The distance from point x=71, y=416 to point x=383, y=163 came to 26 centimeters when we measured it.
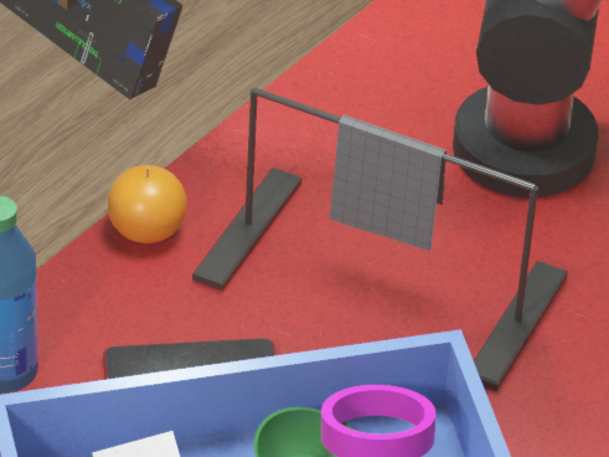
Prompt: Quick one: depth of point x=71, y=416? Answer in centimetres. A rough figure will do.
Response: 193 centimeters

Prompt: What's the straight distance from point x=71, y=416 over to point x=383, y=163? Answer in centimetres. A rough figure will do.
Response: 26 centimeters

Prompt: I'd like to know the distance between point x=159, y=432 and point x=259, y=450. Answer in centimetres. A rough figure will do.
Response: 7 centimeters

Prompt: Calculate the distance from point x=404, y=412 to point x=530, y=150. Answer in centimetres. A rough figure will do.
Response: 27 centimeters

